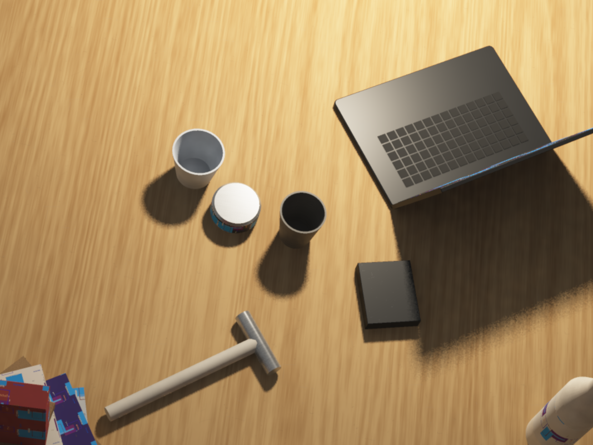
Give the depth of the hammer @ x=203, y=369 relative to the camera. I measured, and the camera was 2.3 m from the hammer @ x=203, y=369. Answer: 2.3 m.
